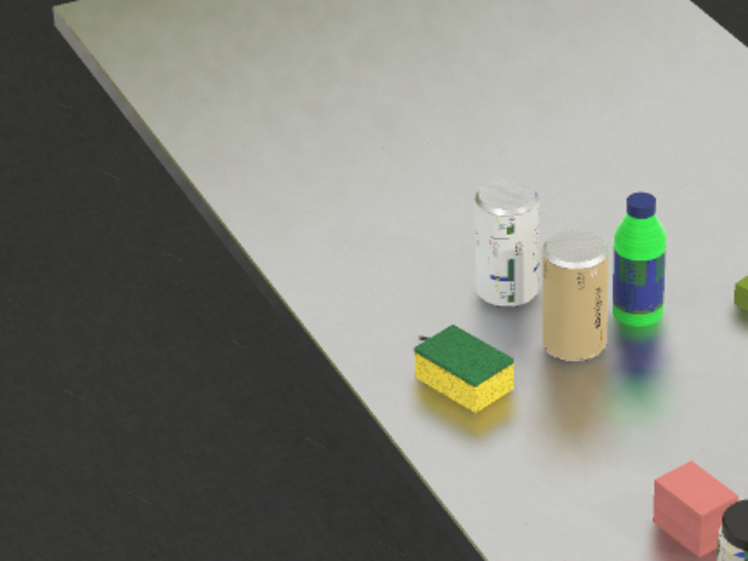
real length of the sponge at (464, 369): 0.1 m
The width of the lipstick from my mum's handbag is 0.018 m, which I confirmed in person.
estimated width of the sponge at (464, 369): 0.06 m
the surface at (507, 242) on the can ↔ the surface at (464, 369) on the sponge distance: 0.17 m
